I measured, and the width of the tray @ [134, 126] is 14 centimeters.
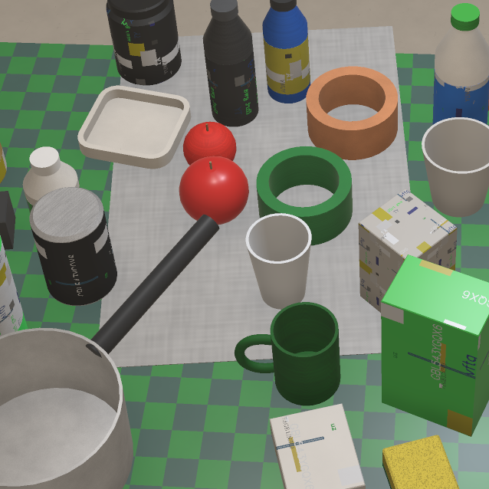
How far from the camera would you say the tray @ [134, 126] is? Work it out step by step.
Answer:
Actual size = 14.0 cm (from the question)
Edge pixels: (86, 118), (183, 135)
Apparent size = √((183 - 86)² + (135 - 118)²) = 98 px
Focal length ≈ 1450 px
Distance = focal length × actual size / apparent size = 1450 × 14.0 / 98 = 207.1 cm
